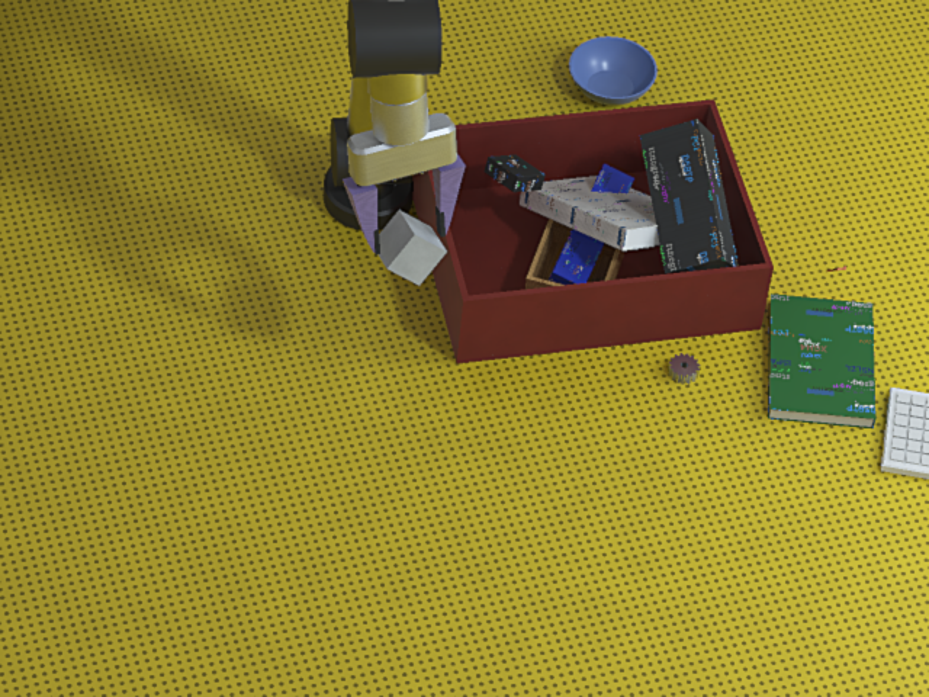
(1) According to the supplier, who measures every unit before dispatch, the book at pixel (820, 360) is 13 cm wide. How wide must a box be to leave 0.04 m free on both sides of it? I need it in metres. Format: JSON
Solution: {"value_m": 0.21}
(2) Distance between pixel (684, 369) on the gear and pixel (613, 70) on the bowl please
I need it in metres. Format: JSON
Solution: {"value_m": 0.53}
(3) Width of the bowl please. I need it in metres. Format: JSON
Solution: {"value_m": 0.1}
